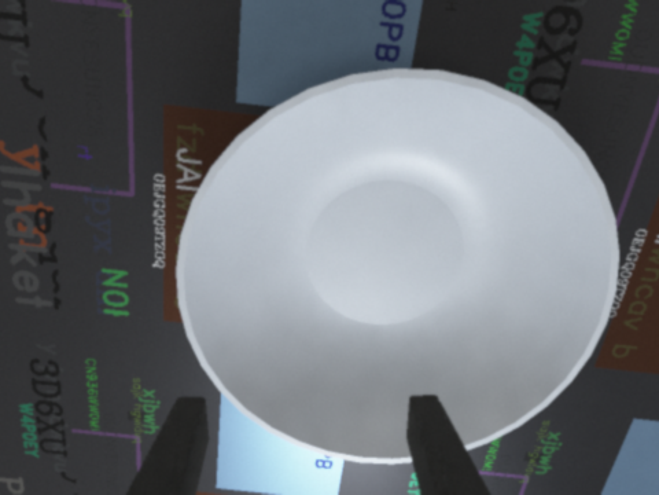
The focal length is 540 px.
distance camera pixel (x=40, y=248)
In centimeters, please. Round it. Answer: Approximately 26 cm.
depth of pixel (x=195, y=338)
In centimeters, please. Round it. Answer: Approximately 22 cm.
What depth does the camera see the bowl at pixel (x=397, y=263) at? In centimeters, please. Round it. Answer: Approximately 25 cm.
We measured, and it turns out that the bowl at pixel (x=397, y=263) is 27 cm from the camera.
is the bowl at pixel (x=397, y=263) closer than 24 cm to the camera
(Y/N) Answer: N.
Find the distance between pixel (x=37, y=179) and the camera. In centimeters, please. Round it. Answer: Approximately 26 cm.
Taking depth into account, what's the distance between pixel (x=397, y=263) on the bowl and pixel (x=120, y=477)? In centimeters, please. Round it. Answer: Approximately 22 cm.
